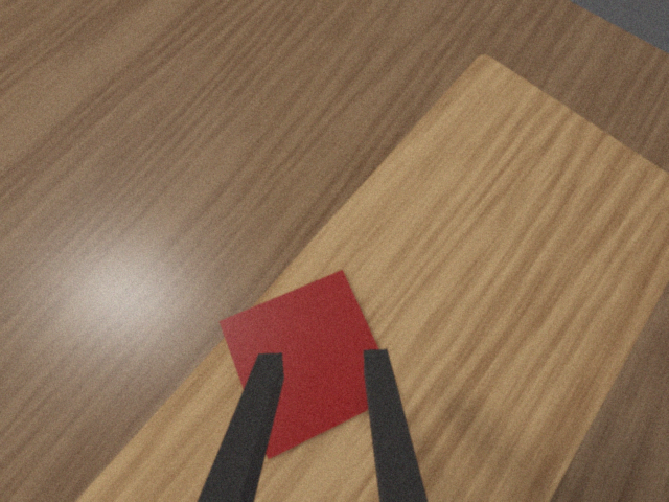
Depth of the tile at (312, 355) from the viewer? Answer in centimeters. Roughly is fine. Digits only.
25
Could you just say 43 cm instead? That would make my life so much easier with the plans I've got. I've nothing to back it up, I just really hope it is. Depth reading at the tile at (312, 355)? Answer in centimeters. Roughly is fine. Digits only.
25
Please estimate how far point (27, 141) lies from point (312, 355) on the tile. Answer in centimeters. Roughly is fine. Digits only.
27
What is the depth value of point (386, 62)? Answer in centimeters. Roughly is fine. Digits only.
33
